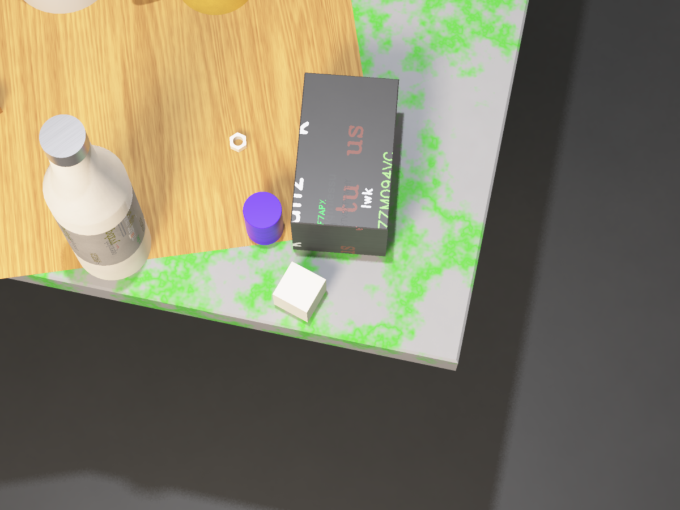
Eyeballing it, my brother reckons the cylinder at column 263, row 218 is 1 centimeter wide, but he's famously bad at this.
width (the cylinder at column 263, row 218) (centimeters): 3
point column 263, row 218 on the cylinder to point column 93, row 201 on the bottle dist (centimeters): 16
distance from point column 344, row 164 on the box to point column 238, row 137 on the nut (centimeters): 12
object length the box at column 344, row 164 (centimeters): 14
